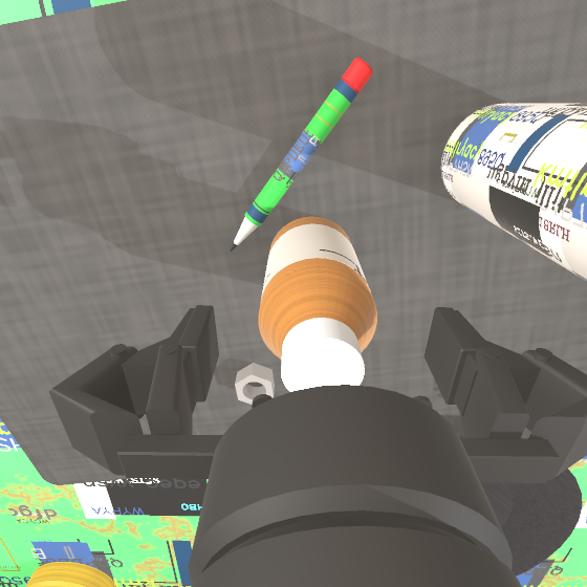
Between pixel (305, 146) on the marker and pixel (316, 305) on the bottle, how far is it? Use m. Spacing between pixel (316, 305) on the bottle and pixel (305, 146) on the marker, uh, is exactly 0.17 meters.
0.17
